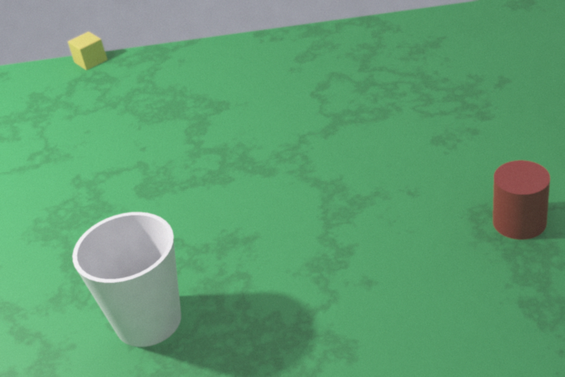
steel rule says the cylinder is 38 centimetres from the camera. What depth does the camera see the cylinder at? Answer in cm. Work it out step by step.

Distance from the camera = 38.0 cm (your figure)
There's nothing to calculate: the depth is 38.0 cm.
